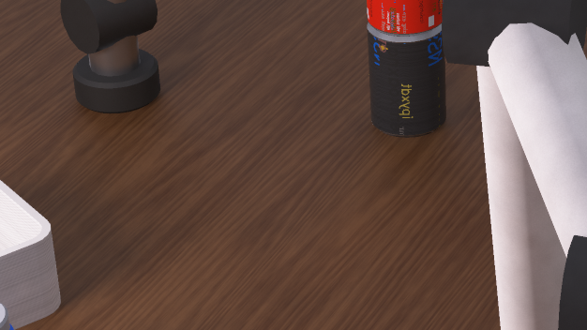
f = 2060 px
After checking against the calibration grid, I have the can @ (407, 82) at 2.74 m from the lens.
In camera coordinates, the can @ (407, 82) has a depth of 2.74 m.
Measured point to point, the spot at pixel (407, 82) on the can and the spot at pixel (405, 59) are 0.04 m apart.
